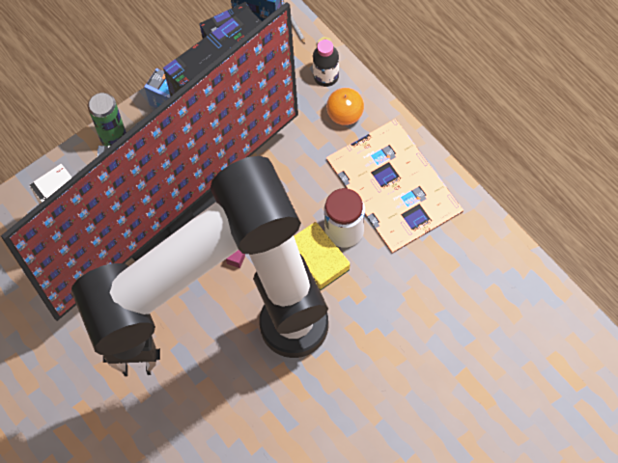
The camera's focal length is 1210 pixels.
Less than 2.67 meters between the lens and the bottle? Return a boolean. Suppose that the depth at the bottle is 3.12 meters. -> False
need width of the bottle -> 0.06 meters.
